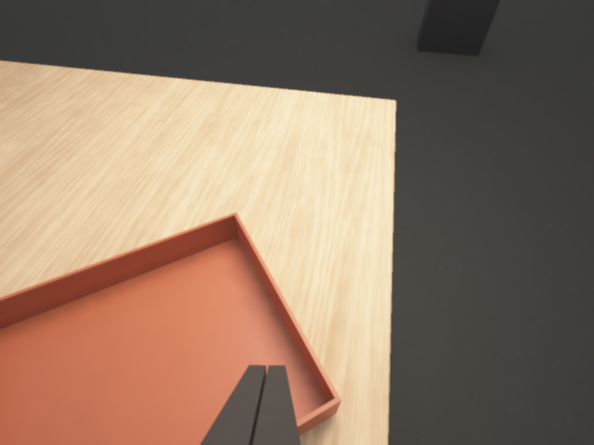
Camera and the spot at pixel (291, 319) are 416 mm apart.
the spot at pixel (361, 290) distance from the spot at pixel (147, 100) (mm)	723
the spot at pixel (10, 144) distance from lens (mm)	746
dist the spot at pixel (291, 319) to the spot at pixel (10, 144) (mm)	758
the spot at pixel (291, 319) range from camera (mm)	416
